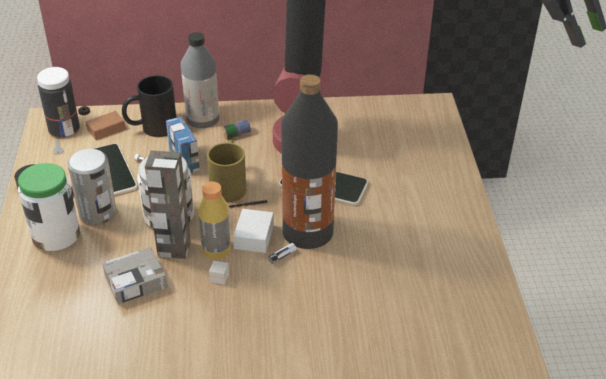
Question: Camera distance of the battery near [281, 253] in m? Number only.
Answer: 1.46

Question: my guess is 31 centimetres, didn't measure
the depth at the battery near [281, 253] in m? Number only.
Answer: 1.46

